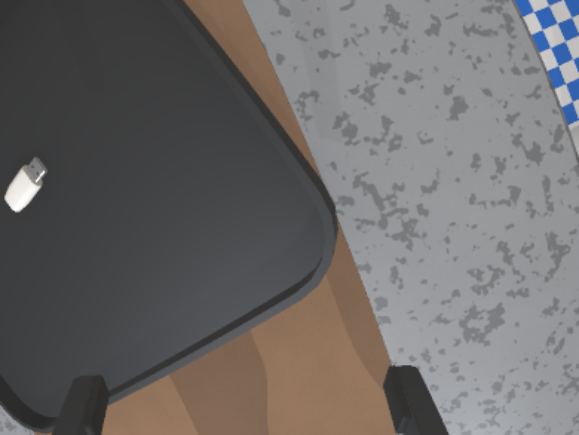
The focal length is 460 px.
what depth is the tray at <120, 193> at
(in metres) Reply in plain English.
Around 0.163 m.
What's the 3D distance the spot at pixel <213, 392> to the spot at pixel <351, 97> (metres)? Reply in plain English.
About 0.129 m.
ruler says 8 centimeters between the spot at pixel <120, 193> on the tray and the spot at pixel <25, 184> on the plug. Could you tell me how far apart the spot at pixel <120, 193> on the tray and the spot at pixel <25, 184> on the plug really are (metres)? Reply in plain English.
No need to estimate: it's 0.08 m.
